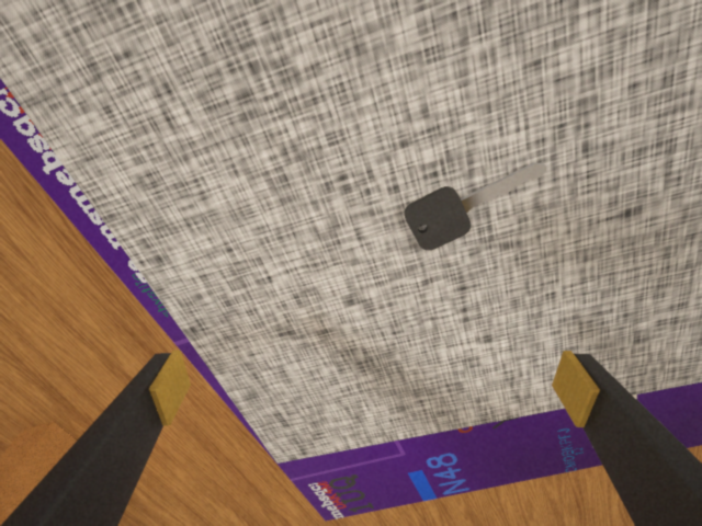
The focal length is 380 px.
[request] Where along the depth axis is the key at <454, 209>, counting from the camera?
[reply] 14 cm
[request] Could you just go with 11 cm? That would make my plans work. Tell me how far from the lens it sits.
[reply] 14 cm
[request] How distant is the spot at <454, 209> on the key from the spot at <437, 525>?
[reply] 174 cm
